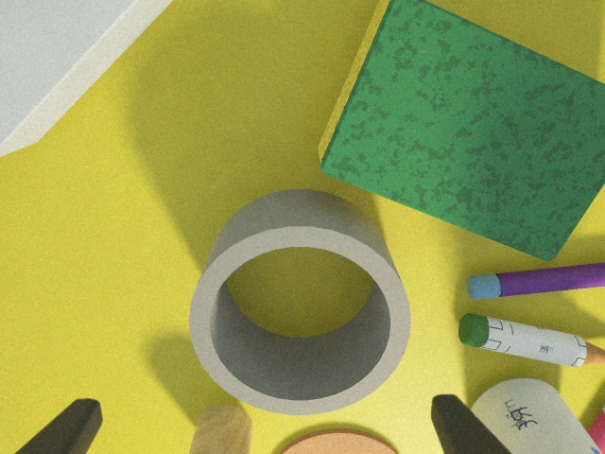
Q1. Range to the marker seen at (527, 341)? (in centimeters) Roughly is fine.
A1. Roughly 24 centimeters from the viewpoint.

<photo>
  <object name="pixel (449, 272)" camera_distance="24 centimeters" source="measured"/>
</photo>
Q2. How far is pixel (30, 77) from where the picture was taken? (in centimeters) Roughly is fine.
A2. 17 centimeters from the camera.

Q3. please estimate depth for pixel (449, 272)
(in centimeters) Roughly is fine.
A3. It's 24 centimeters, as stated.

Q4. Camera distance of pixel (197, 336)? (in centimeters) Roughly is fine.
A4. Depth: 20 centimeters.

